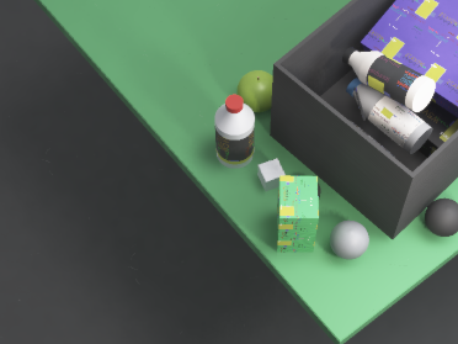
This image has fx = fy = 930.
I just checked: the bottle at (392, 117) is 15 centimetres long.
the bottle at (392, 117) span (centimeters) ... 15
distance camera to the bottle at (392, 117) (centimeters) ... 143
